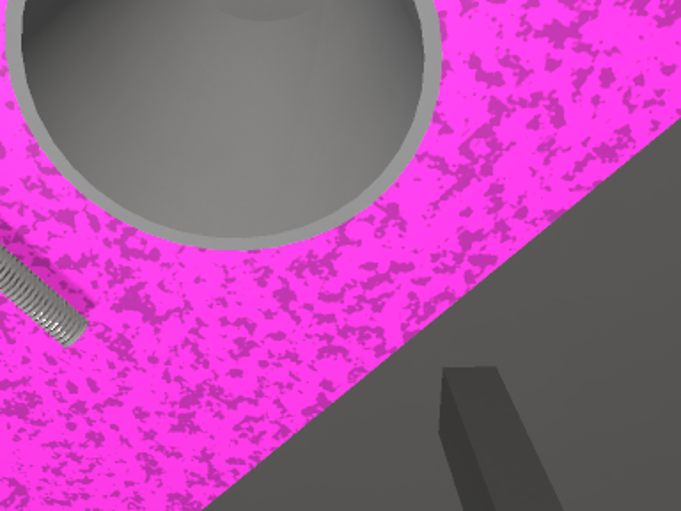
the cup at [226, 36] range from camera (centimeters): 24.4
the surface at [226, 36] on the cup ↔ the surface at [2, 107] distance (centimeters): 7.6
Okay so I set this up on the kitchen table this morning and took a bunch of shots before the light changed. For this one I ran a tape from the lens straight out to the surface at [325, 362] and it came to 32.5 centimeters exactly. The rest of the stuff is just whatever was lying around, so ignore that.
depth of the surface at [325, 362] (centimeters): 32.5
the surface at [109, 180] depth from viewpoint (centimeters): 18.7
